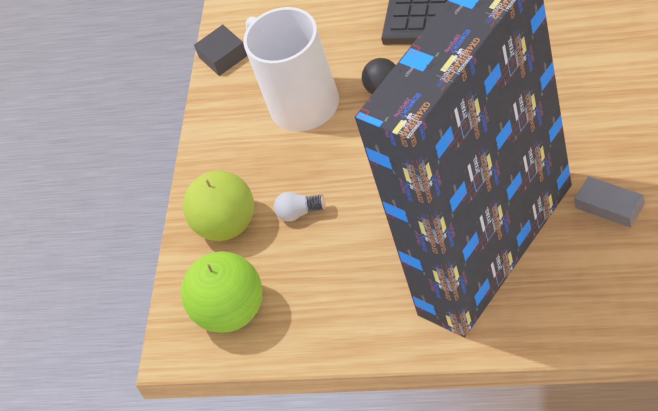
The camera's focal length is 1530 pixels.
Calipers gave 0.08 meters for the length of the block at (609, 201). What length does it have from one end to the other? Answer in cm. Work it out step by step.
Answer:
True size = 8.0 cm, as given
Answer: 8.0 cm
